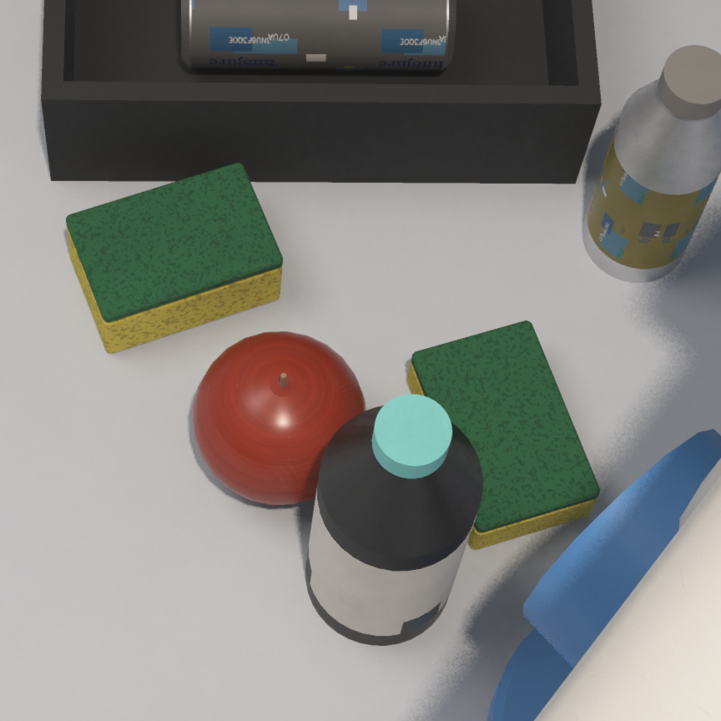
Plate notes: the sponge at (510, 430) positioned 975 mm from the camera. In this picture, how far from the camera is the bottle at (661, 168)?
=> Approximately 950 mm.
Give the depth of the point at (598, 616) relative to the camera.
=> Approximately 752 mm.
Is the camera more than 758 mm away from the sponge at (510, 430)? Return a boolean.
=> True
